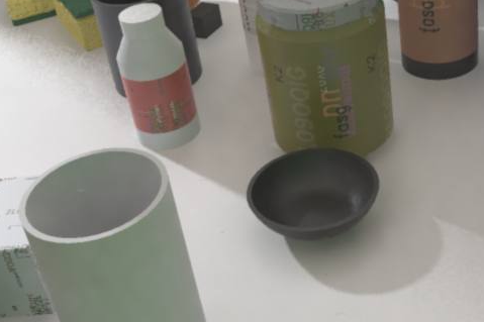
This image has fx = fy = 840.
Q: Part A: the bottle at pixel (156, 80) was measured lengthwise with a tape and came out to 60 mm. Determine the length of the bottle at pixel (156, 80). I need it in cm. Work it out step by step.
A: True span ≈ 6.0 cm (from the question)
Answer: 6.0 cm
